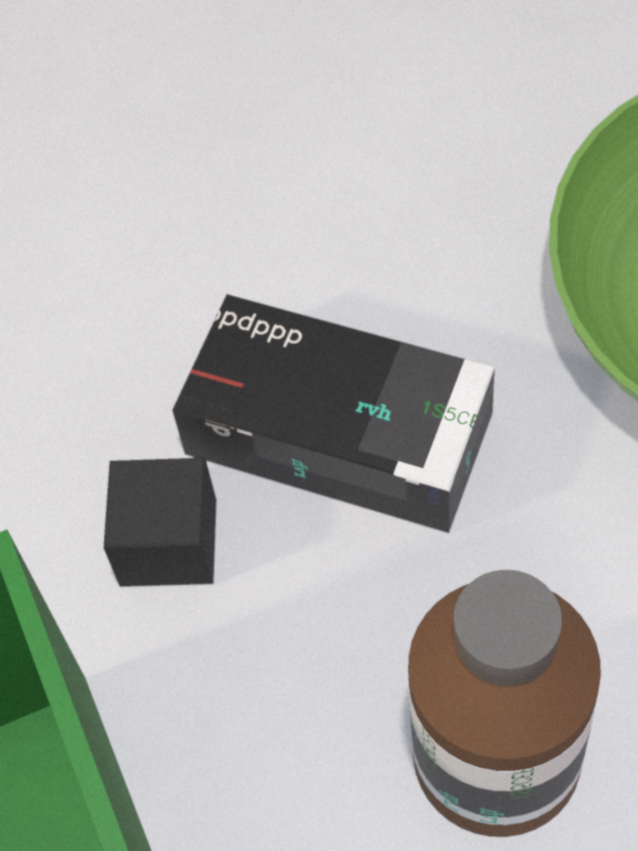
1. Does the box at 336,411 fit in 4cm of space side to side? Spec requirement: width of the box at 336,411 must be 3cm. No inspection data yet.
no
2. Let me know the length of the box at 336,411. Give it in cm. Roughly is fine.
11cm
